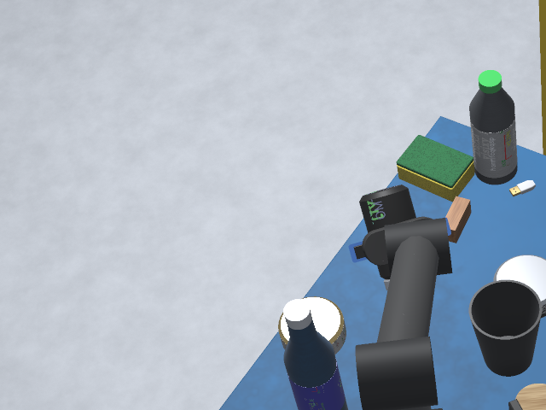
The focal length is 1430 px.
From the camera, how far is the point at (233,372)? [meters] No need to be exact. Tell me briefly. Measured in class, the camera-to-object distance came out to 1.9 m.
According to the information above, 1.9 m.
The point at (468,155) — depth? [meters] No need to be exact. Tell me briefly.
1.4 m.
